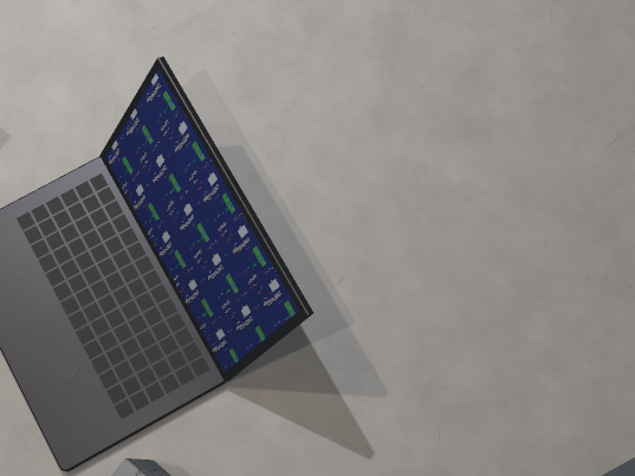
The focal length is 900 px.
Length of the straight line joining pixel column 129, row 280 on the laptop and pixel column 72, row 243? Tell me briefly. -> My estimate is 3.1in.
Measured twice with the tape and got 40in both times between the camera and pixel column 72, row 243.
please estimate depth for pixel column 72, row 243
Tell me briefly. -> 40in, as you mentioned.
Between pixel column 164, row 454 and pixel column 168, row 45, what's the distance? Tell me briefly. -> Straight line: 19.1in.
